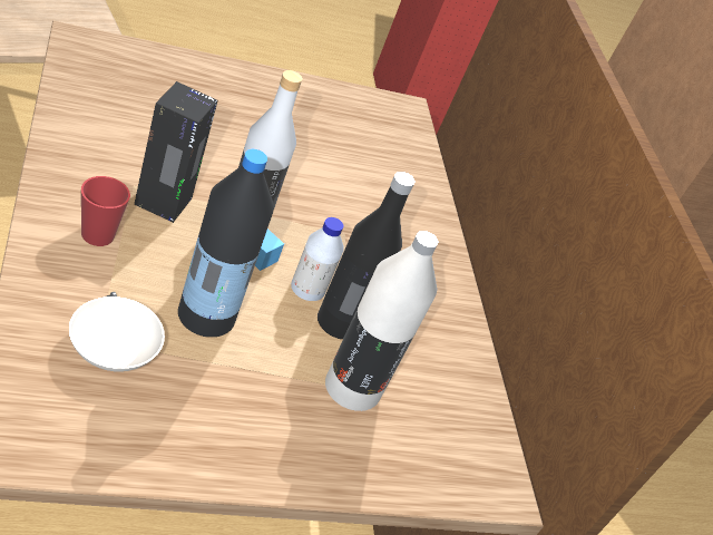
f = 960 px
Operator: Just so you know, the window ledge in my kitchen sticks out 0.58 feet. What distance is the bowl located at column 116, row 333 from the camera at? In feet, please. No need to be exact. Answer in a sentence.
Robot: Measured from the camera, the bowl located at column 116, row 333 is 4 feet away.
